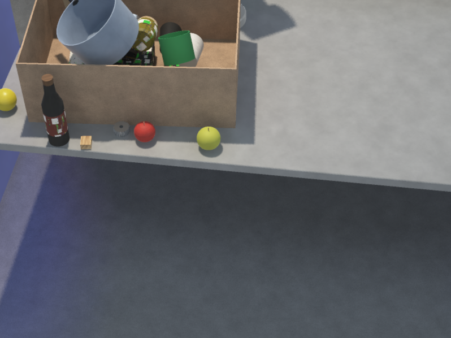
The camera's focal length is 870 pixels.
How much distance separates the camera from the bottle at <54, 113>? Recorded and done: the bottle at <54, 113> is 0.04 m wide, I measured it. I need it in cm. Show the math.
True size = 4.0 cm (from the question)
Endpoints: (43, 112), (63, 108)
Apparent size = sqrt((63 - 43)**2 + (112 - 108)**2) = 20 px
Depth = focal length * true size / apparent size = 870 * 4.0 / 20 = 174.0 cm
